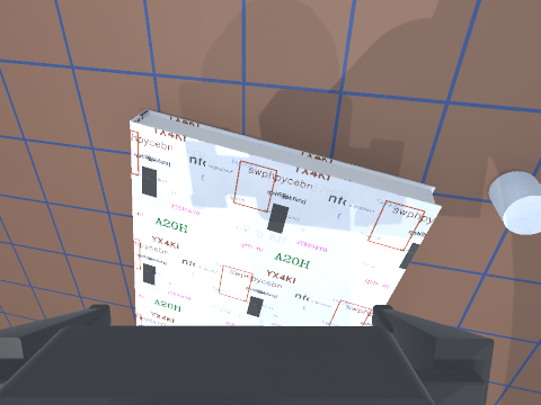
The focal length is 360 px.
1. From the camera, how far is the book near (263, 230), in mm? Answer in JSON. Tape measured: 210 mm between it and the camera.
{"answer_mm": 210}
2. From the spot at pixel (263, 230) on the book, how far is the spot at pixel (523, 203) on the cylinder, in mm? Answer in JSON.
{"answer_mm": 128}
